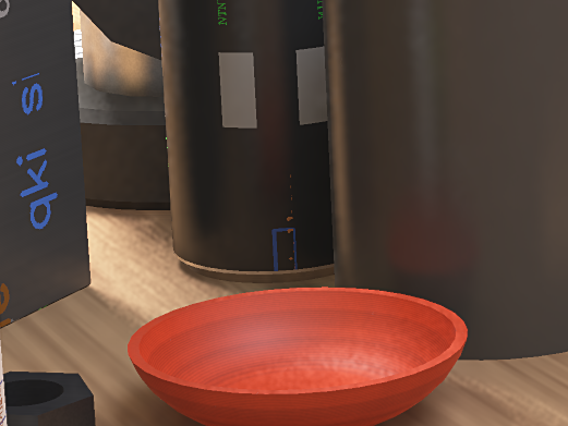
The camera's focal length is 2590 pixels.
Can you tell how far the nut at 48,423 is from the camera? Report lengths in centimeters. 64.5
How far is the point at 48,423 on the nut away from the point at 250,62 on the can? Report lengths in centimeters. 17.2
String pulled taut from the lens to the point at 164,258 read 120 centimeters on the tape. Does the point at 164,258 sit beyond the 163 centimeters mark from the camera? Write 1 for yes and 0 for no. 0
